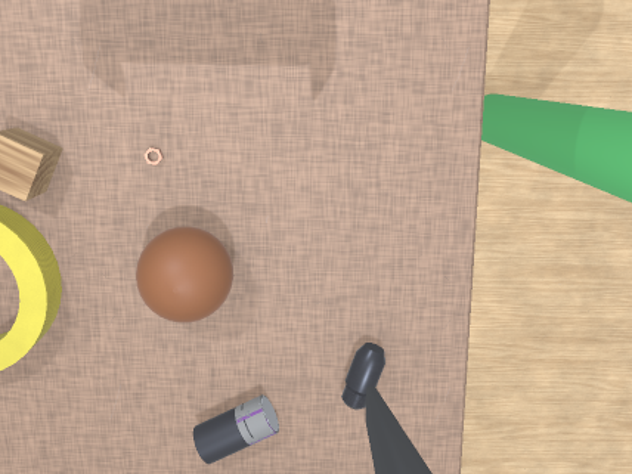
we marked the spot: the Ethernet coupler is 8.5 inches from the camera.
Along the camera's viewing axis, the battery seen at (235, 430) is 16.1 inches out.
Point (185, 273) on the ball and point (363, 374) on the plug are 5.2 inches apart.
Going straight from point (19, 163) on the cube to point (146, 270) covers 3.8 inches.
